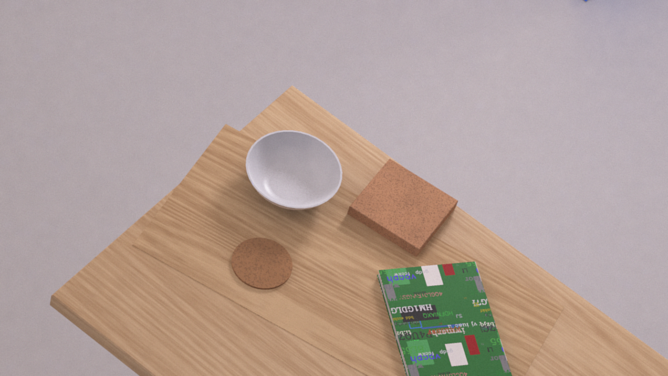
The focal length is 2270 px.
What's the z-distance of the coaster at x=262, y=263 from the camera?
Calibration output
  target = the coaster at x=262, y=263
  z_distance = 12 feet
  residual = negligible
12 feet
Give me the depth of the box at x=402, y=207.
12.3 feet
